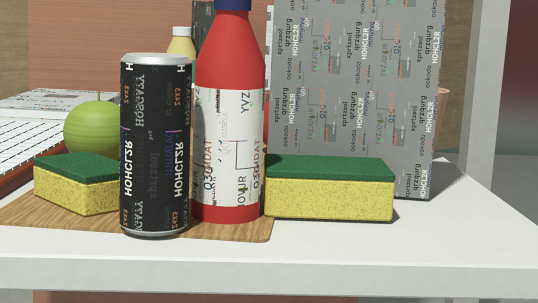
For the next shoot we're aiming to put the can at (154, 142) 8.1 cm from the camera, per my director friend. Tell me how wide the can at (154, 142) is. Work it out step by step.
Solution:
Distance: about 57.0 cm
Endpoints: (119, 144), (190, 144)
Size in the image = 190 - 119 = 71 px
Focal length: about 760 px
Real size = distance * size in the image / focal length = 57.0 * 71 / 760 = 5.3 cm
